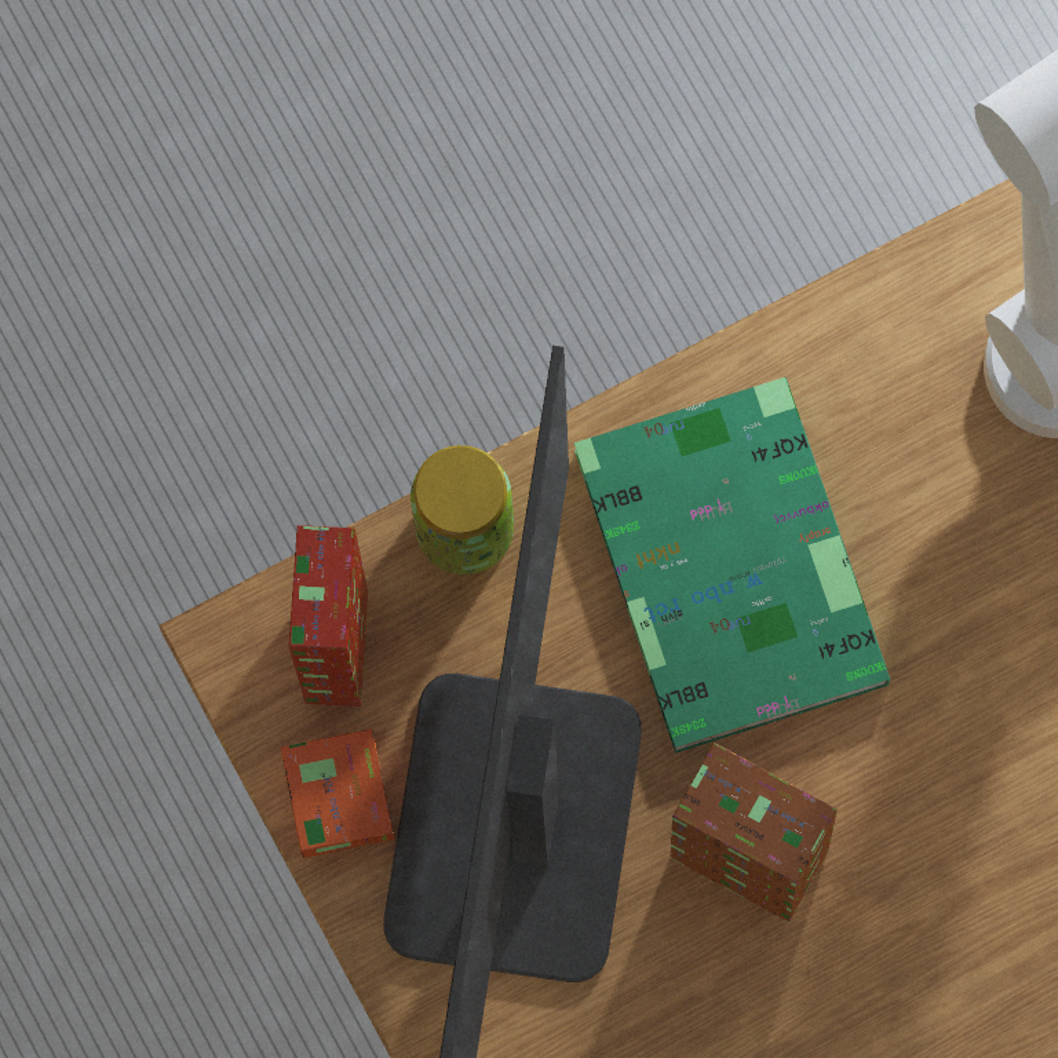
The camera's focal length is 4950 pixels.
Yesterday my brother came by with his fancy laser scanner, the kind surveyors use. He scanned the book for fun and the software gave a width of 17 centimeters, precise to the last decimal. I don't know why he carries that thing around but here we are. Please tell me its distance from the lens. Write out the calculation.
Actual size ≈ 17.0 cm (given)
Opposite edges: (624, 599), (838, 528)
Apparent size = sqrt((838 - 624)^2 + (599 - 528)^2) = 225 px
Depth = focal length * actual size / apparent size = 4950 * 17.0 / 225 = 374.0 cm
